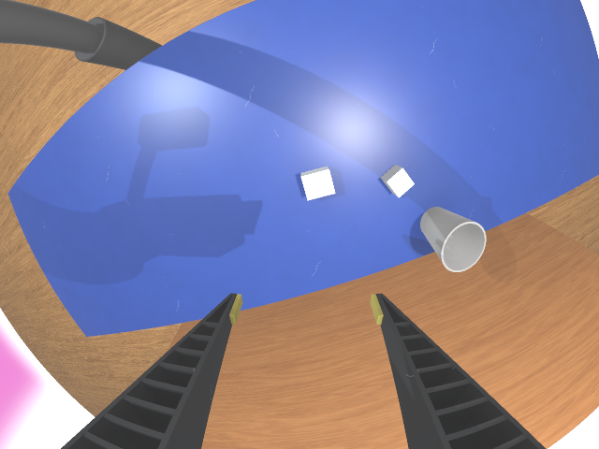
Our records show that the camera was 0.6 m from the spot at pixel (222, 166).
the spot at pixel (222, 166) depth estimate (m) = 0.6
